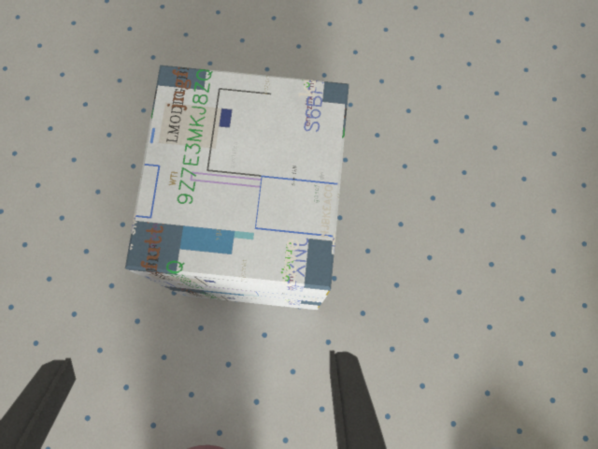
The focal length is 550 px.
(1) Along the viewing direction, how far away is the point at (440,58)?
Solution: Somewhere near 27.5cm.
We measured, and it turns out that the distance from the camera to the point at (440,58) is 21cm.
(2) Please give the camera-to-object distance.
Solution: 21cm.
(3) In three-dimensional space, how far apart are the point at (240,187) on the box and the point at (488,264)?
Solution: It comes to 10.7cm.
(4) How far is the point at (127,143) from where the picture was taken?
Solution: 20.1cm from the camera.
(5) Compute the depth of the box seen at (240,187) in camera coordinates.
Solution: 12.6cm.
